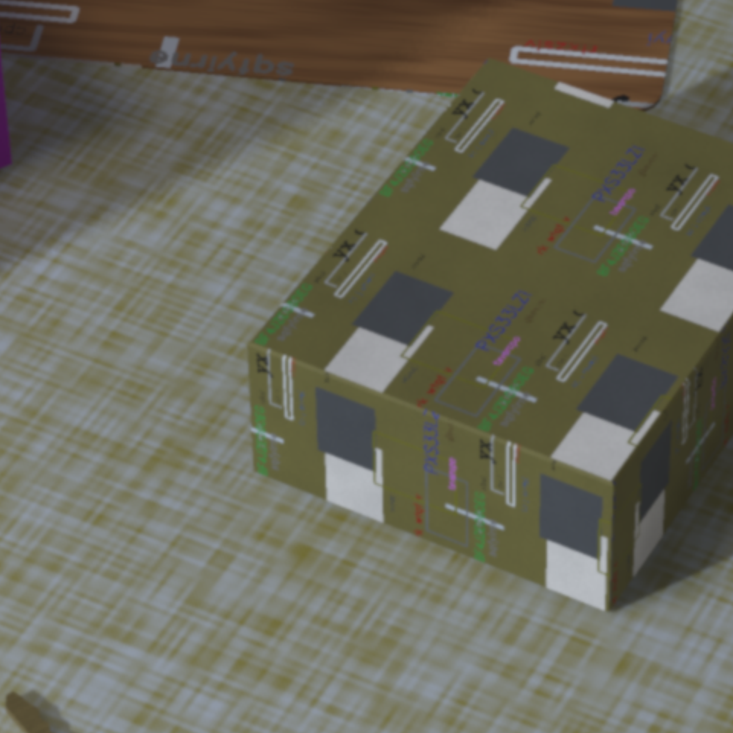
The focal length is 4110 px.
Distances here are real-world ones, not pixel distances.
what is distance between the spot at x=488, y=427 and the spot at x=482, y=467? 1.2 cm
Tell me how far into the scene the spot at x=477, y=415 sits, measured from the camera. 102.3 cm
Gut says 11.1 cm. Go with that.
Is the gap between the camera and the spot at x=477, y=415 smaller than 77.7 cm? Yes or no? no
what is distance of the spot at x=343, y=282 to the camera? 105.9 cm
